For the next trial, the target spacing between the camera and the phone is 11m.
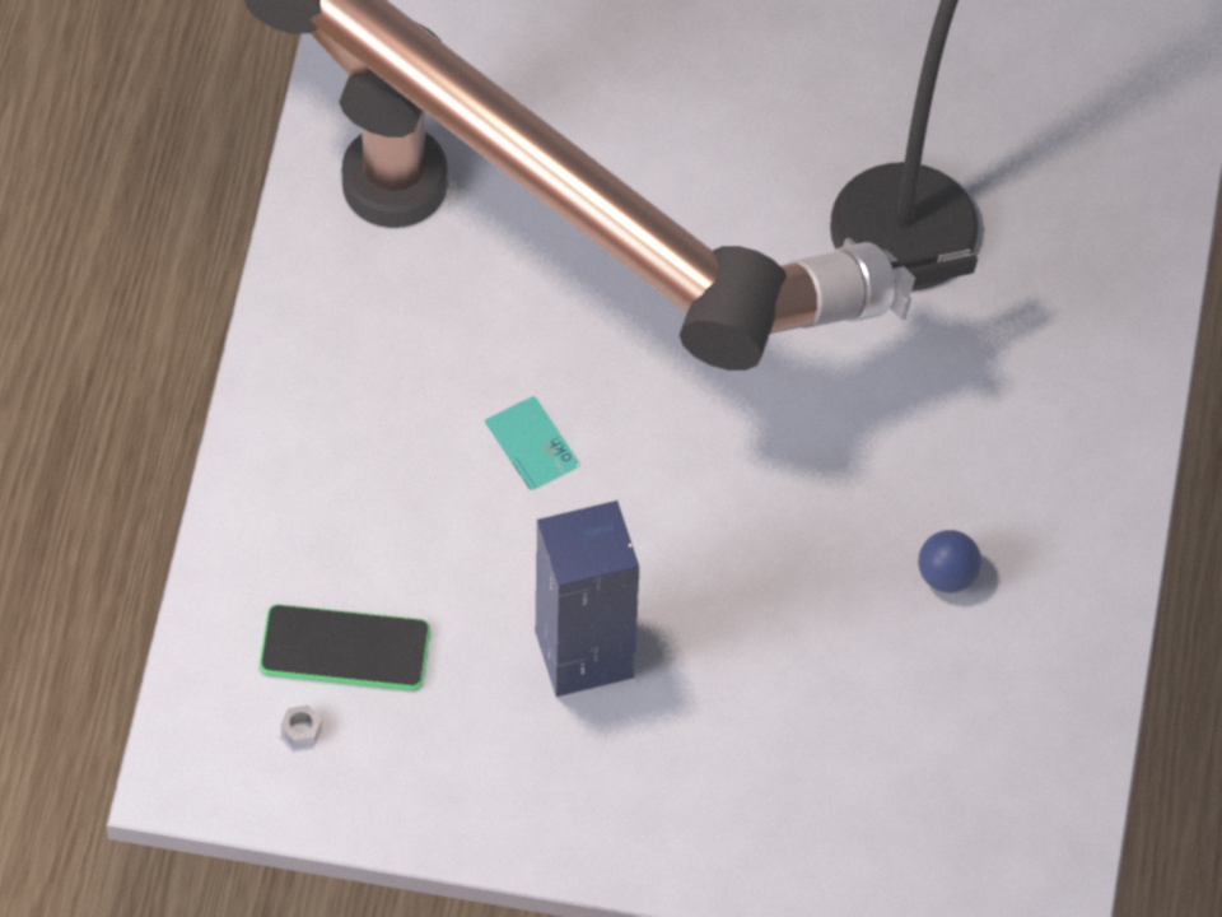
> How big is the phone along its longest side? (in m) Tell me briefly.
The longest visible dimension of the phone is 0.15m.
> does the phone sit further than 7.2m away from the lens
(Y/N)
N
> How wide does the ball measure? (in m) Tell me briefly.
In reality, the ball is 0.06m wide.
